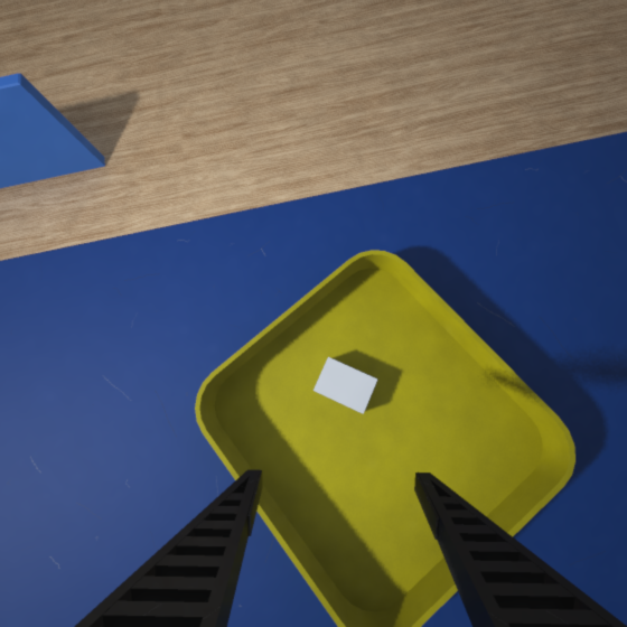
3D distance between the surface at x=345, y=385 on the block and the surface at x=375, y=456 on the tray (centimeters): 6
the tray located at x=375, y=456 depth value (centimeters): 25
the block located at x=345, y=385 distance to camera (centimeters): 25
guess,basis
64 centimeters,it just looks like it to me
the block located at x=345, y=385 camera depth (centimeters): 25
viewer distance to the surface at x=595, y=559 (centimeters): 23
